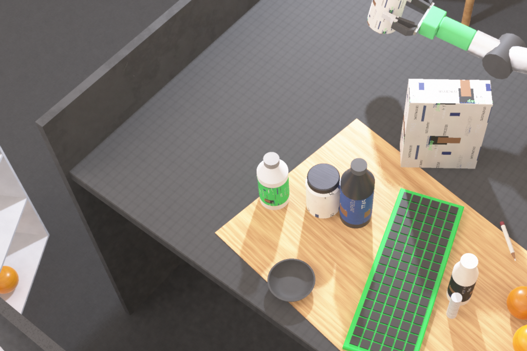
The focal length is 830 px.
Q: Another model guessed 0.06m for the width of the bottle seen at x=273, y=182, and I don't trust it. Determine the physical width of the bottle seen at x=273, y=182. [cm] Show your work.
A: Distance from the camera ≈ 156.1 cm
Opposite edges: (258, 182), (288, 179)
Size in the image = √((288 - 258)² + (182 - 179)²) = 30 px
Real size = distance from the camera × size in the image / focal length = 156.1 × 30 / 830 = 5.6 cm
